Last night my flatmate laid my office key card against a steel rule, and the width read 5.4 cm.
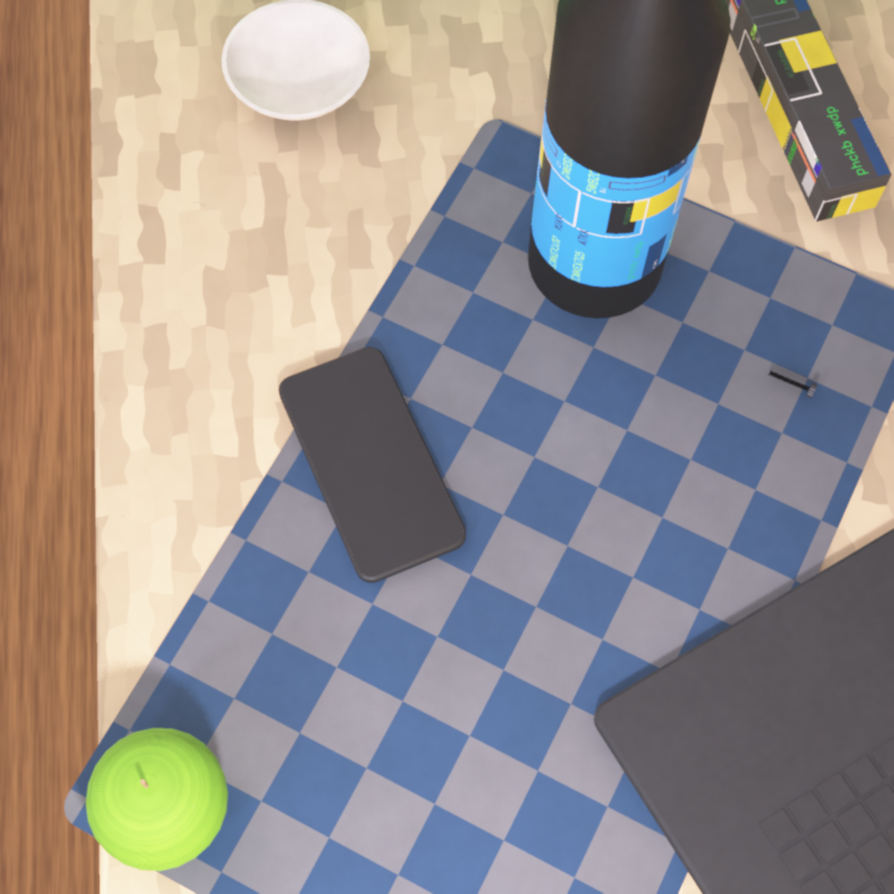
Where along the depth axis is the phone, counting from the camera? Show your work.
Physical size ~ 6.9 cm
Edges: (319, 486), (423, 440)
Size in the image = sqrt((423 - 319)**2 + (486 - 440)**2) = 114 px
Focal length ~ 1470 px
Depth = focal length * physical size / size in the image = 1470 * 6.9 / 114 = 89.0 cm
